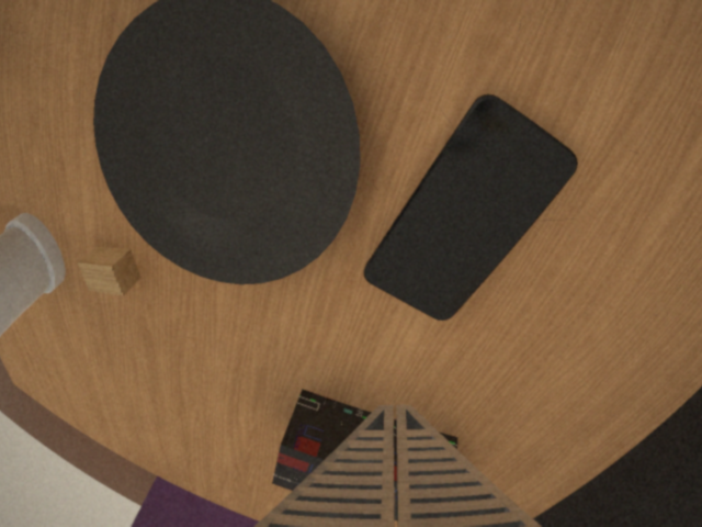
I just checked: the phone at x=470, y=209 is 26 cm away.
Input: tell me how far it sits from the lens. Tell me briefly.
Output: 26 cm, going by the figure you gave.
